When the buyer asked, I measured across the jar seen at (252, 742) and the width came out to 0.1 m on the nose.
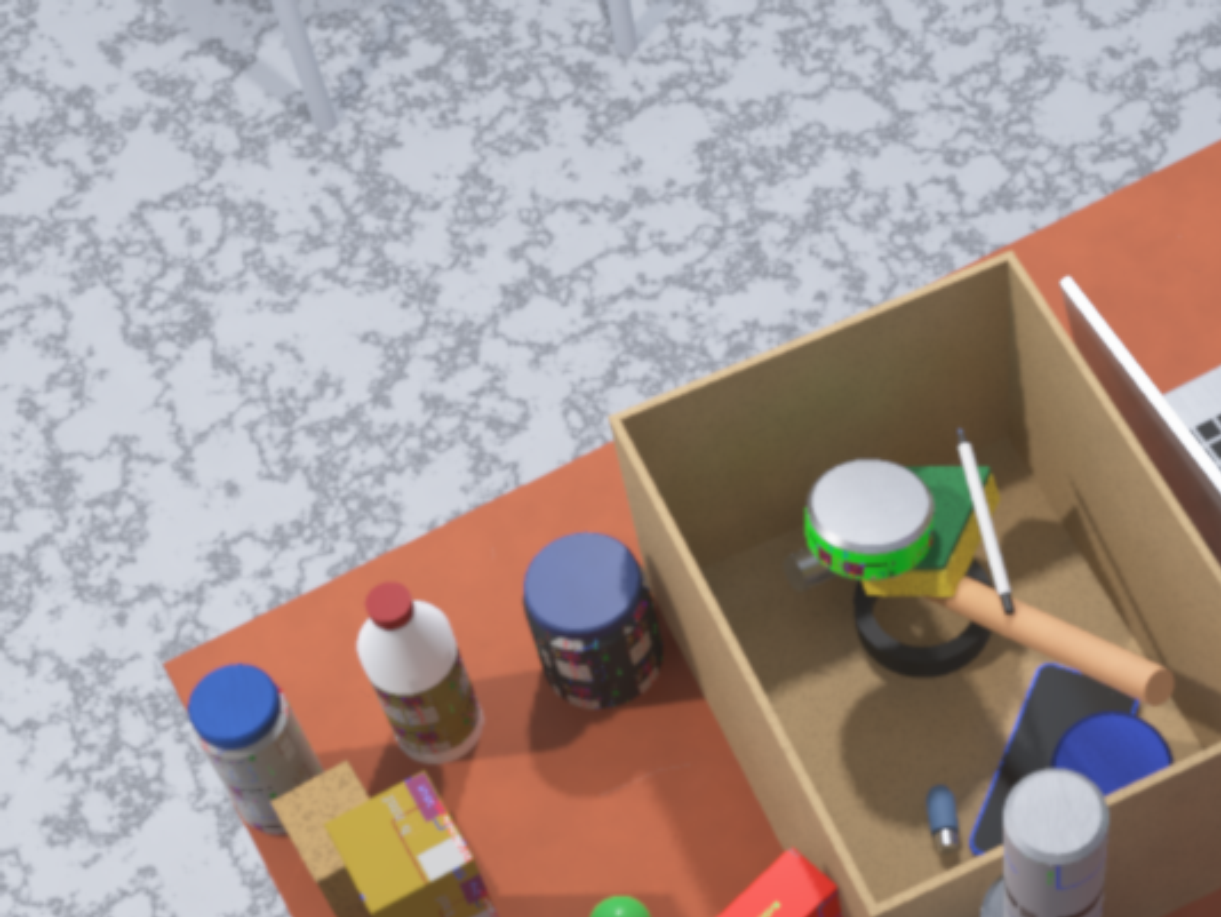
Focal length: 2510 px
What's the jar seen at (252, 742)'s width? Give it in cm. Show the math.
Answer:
True size ≈ 10.0 cm (your figure)
No estimate is needed, so the answer is 10.0 cm.
